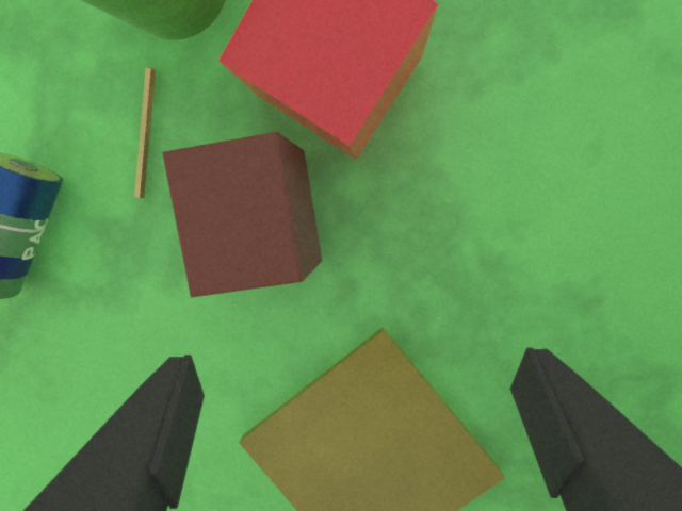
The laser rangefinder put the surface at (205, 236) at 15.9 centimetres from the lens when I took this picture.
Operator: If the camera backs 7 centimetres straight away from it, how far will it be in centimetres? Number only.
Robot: 22.9
